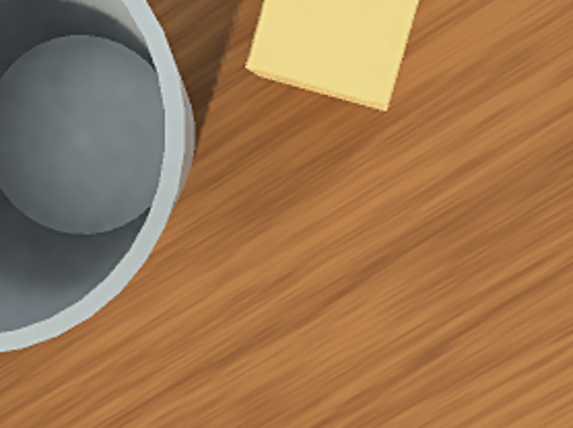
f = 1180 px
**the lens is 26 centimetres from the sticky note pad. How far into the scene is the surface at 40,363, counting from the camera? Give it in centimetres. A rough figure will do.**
Approx. 26 centimetres.

